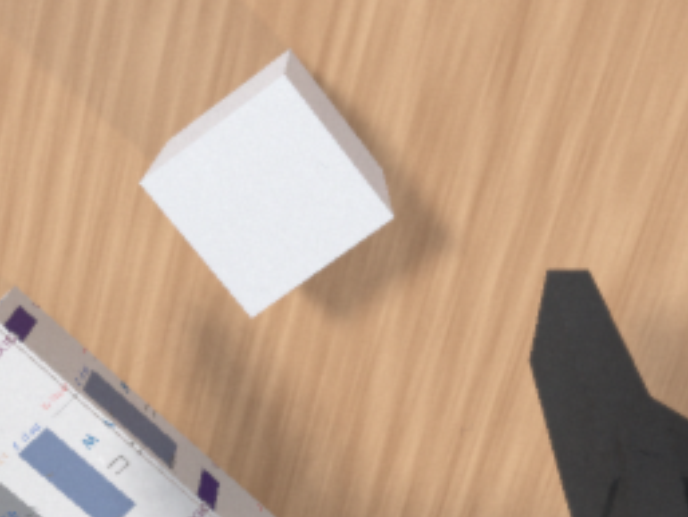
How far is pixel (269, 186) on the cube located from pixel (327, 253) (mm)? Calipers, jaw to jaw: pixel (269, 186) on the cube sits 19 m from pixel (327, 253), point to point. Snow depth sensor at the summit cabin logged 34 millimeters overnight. About 19 millimeters, going by the photo. Is 19 m a typo?
